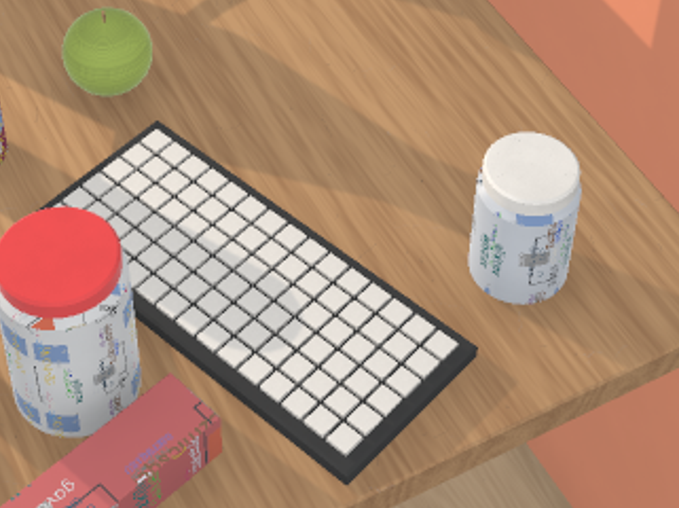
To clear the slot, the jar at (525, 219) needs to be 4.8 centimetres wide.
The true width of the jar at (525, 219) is 6.5 centimetres.
